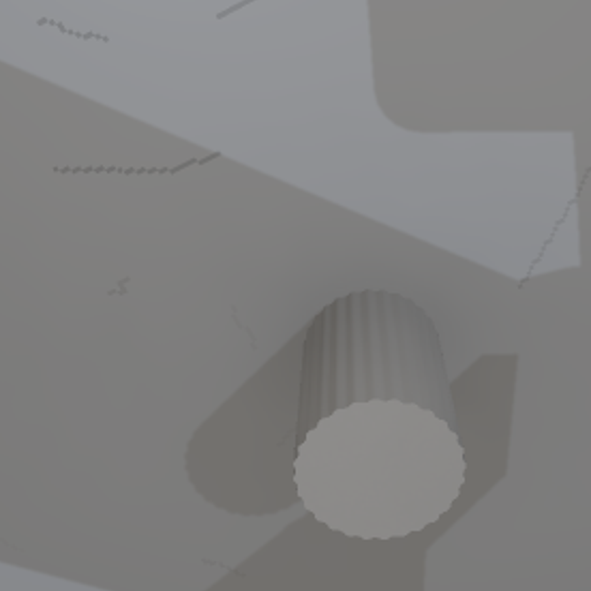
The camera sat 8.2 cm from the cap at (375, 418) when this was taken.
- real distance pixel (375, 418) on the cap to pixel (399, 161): 3.1 cm
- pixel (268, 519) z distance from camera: 12 cm
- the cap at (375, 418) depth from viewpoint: 8.2 cm
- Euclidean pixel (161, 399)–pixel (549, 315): 5.2 cm
